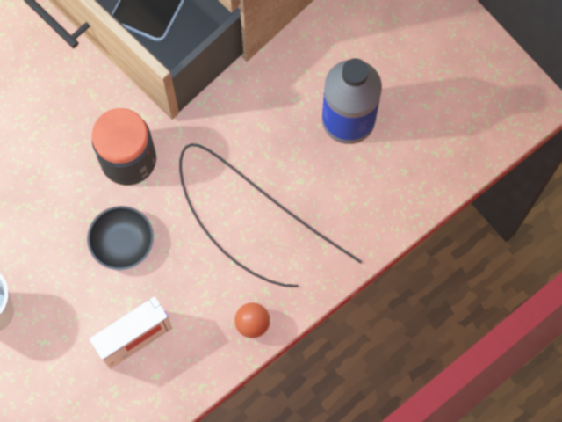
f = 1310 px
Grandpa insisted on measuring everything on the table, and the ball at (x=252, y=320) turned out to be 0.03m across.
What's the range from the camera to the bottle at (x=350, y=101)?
That's 1.11m.

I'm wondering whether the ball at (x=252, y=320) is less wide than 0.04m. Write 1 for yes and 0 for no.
1

